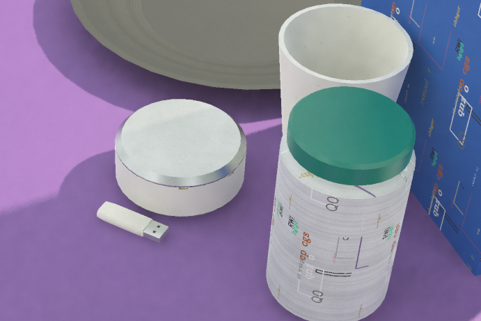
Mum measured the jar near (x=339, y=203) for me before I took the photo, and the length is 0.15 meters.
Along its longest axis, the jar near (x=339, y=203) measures 0.15 meters.
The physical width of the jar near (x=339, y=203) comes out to 0.077 meters.
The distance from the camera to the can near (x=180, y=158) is 0.751 meters.
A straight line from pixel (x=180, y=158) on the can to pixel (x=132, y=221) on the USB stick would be 0.054 meters long.
